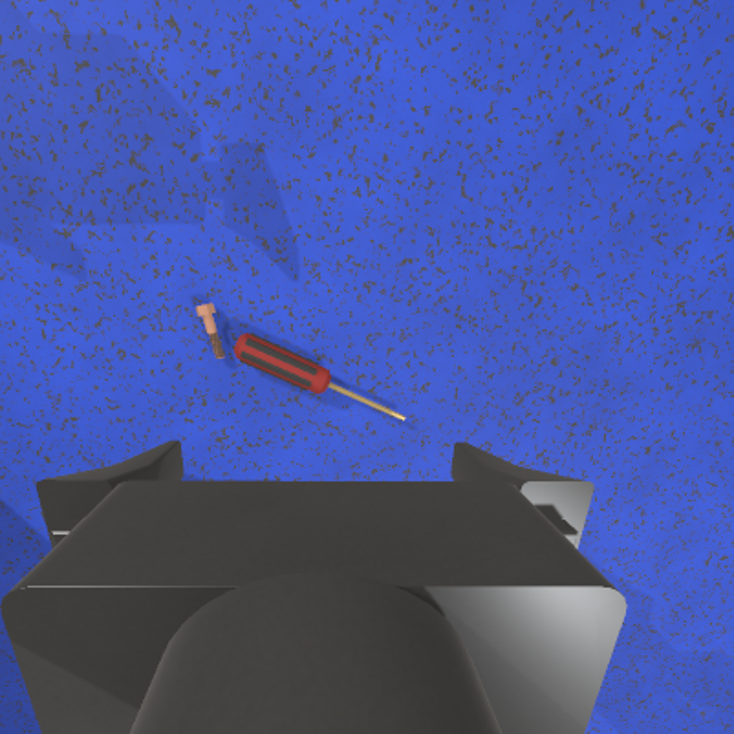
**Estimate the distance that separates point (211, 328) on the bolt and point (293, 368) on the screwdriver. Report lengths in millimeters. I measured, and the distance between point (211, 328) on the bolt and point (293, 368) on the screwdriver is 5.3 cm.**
53

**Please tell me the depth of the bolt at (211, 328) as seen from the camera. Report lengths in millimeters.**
211

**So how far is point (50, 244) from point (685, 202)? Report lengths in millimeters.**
352

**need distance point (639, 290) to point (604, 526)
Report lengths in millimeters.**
166

